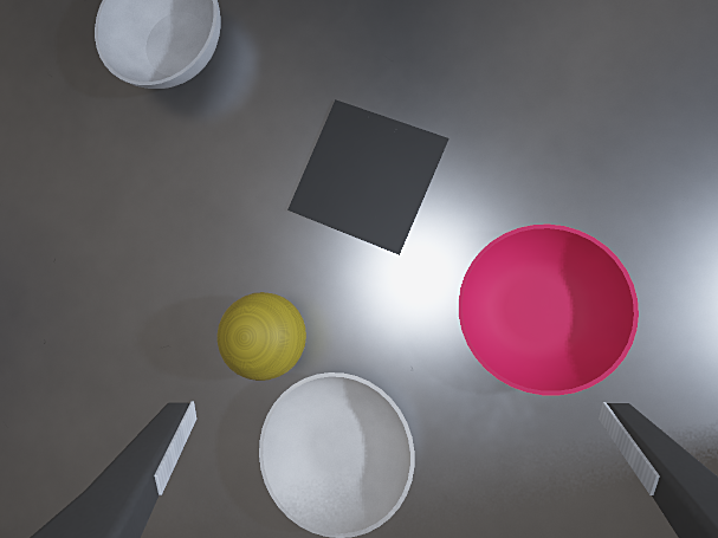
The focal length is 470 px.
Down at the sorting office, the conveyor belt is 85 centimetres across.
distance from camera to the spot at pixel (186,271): 41.6 centimetres
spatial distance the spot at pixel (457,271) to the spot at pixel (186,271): 23.3 centimetres
